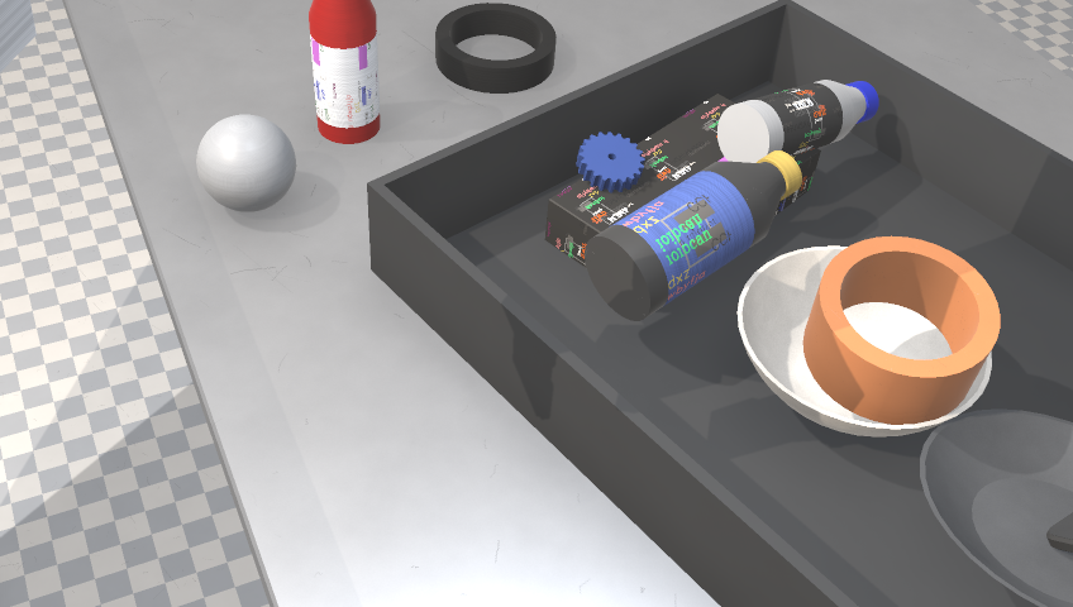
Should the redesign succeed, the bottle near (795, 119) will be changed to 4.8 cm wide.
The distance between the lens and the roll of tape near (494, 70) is 92.5 cm.
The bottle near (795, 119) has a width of 4.4 cm.
